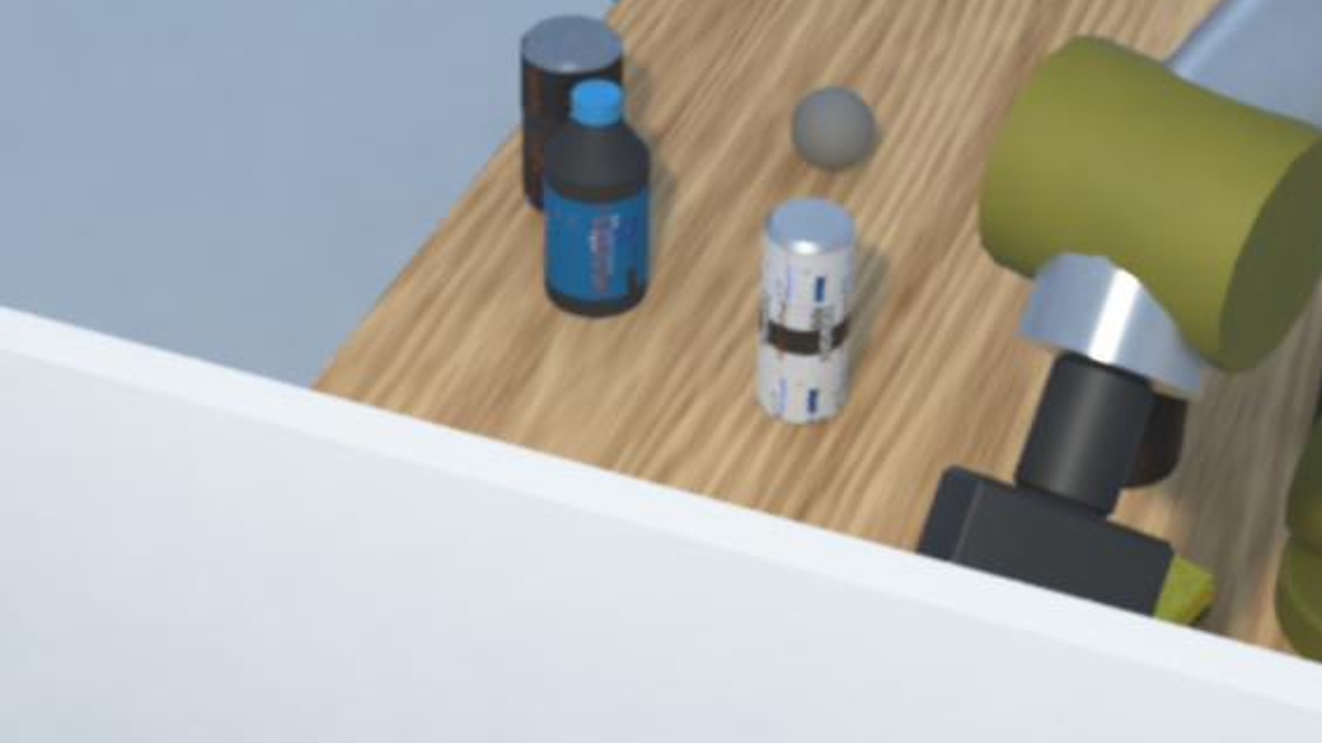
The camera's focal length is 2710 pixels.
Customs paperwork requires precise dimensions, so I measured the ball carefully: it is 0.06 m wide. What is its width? 0.06 m
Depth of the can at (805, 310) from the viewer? about 1.71 m
